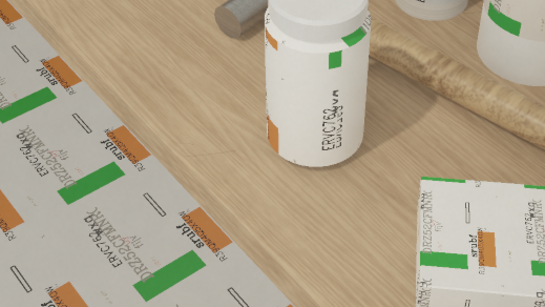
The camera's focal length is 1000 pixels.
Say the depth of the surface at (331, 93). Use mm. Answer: 587
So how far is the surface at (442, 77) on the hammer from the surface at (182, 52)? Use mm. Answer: 187
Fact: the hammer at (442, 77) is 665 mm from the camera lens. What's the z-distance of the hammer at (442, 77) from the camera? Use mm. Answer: 665
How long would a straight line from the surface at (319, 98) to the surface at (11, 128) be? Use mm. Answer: 1361
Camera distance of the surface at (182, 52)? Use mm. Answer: 718
